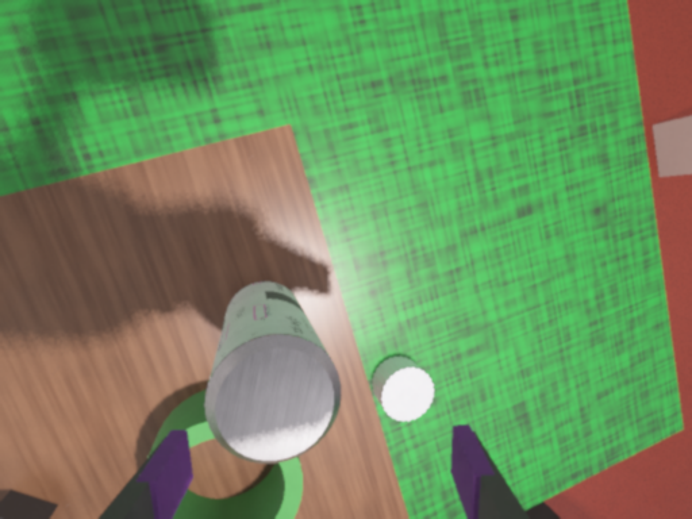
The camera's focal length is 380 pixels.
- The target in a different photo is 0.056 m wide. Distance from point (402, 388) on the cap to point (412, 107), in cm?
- approximately 20.9 centimeters
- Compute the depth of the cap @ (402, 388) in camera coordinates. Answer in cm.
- approximately 28.2 centimeters
